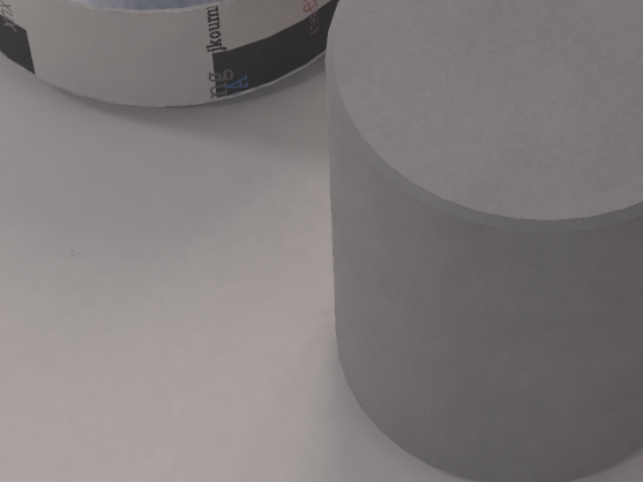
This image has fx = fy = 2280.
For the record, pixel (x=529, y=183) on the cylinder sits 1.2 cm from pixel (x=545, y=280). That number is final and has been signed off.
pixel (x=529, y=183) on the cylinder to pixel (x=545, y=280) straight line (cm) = 1.2
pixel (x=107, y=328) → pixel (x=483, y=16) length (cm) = 7.6
